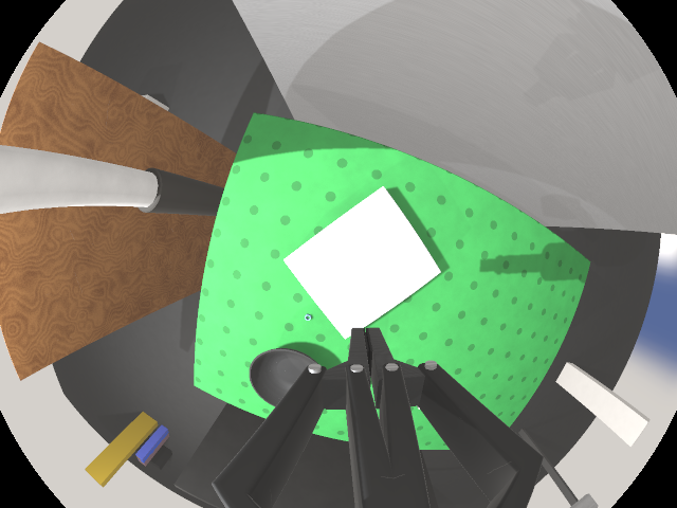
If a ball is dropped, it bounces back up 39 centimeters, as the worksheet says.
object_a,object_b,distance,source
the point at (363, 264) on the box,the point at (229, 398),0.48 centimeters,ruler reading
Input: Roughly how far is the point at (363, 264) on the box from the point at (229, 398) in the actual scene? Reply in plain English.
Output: I think there's been a mix-up: it looks like 41.4 centimeters, not 0.48 centimeters.
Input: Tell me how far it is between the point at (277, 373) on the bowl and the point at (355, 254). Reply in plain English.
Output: My estimate is 26.5 centimeters.
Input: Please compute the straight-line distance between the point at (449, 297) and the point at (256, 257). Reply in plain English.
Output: Roughly 32.6 centimeters.
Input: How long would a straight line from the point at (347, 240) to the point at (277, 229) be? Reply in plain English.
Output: Close to 11.6 centimeters.
